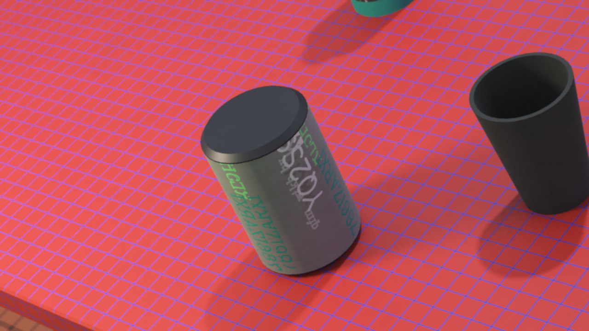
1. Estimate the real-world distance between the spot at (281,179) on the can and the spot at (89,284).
20.7 cm.
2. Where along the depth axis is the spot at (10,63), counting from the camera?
138.6 cm.
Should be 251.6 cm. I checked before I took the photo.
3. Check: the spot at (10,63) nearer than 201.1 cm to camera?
No.
